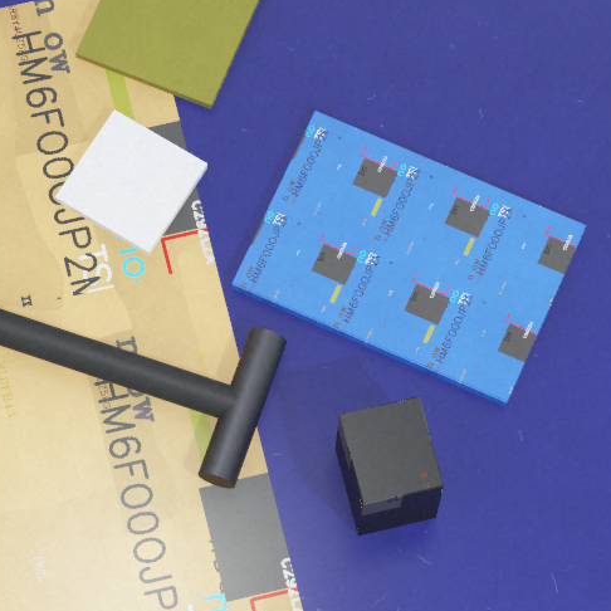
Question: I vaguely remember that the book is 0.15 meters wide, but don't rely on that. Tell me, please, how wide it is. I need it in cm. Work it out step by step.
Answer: Depth ≈ 224.9 cm
Opposite edges: (368, 347), (447, 166)
Size in pixels = sqrt((447 - 368)^2 + (347 - 166)^2) = 197 px
Focal length ≈ 3220 px
Actual size = depth * size in pixels / focal length = 224.9 * 197 / 3220 = 13.8 cm
